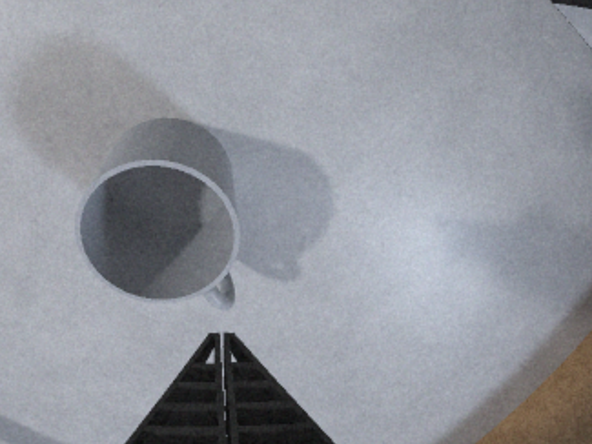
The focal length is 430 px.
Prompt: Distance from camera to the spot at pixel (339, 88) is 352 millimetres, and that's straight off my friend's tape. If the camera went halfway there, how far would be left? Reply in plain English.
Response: That comes to 176 millimetres.

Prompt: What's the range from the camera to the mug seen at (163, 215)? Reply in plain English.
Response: Depth: 373 millimetres.

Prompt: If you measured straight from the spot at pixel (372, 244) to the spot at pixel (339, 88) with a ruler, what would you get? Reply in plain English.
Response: 162 millimetres

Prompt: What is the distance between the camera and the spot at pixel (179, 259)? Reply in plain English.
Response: That's 349 millimetres.

